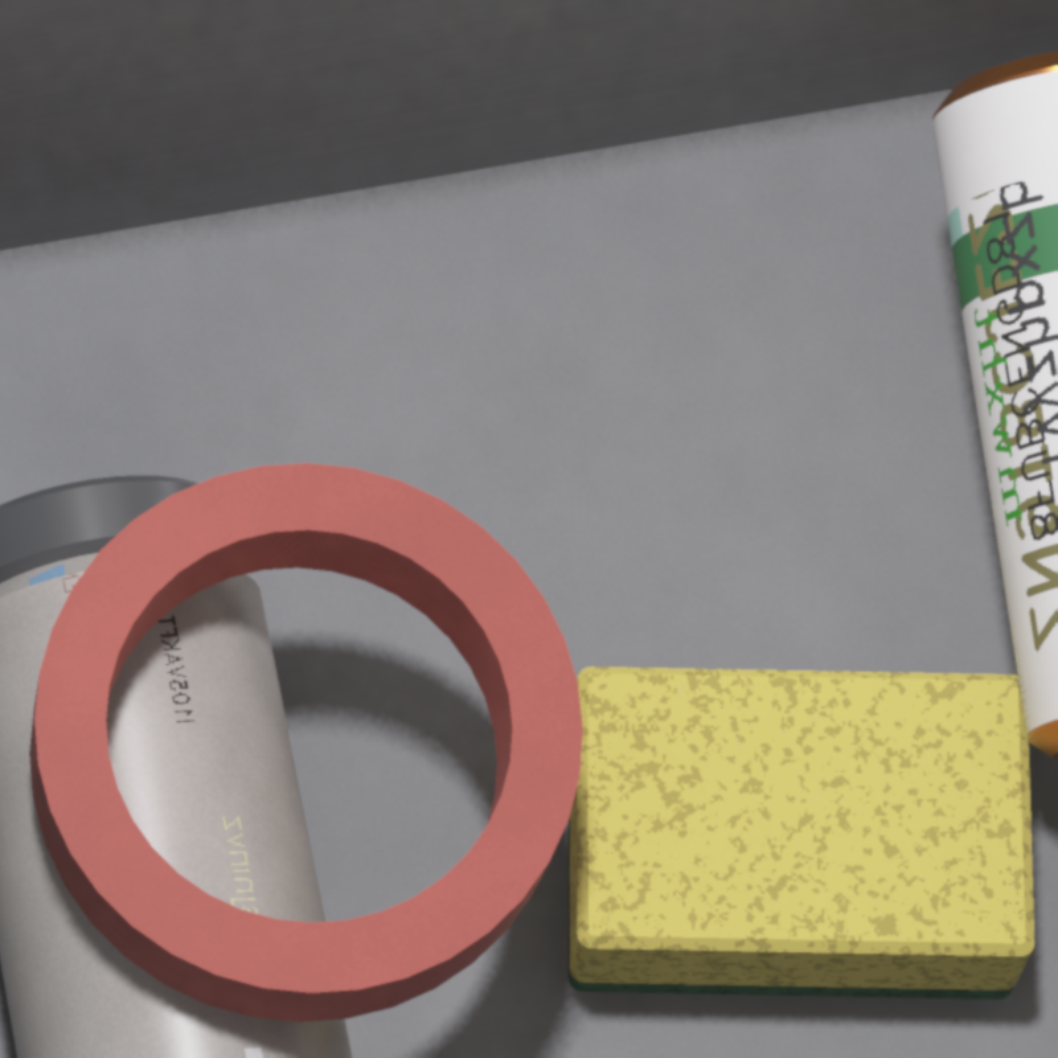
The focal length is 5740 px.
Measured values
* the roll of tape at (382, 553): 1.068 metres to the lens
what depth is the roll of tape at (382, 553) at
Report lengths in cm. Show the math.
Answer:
Distance: about 106.8 cm (given)
No estimate is needed, so the answer is 106.8 cm.
